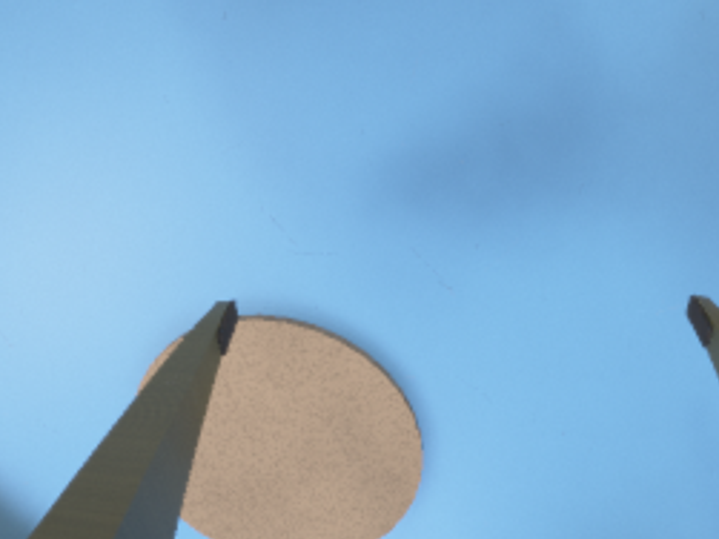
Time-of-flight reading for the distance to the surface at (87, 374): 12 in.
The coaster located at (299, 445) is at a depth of 11.8 in.
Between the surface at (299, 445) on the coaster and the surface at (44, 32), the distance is 8.2 in.
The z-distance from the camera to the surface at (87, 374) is 12 in.
